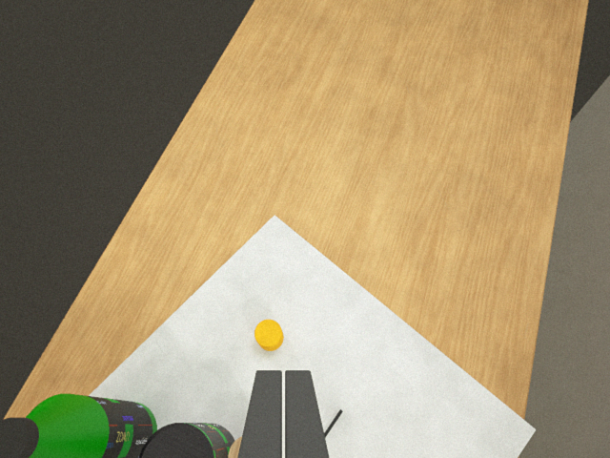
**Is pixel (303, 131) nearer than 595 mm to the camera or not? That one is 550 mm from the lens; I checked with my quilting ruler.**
yes

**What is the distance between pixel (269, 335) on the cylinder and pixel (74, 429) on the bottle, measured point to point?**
~186 mm

